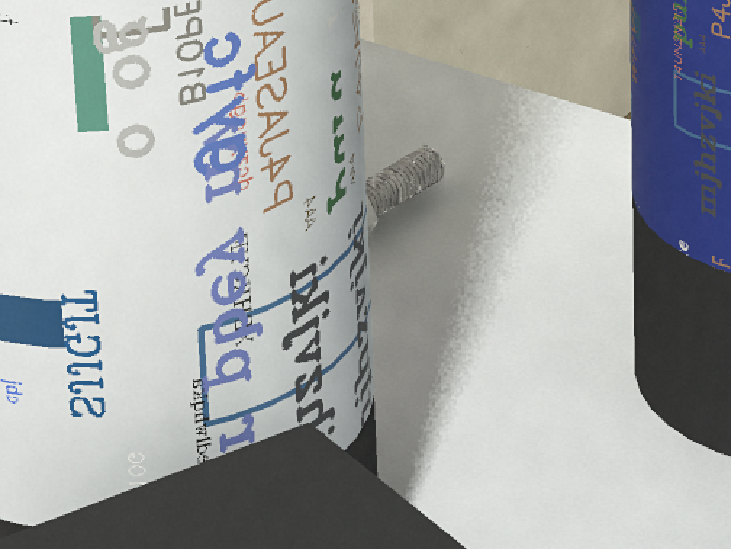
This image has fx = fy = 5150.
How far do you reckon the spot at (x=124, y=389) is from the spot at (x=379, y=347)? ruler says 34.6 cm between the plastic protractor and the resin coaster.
Looks like 14.6 cm.

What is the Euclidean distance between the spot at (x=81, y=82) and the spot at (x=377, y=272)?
Just about 20.3 cm.

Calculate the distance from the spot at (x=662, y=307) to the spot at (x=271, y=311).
Estimated: 12 cm.

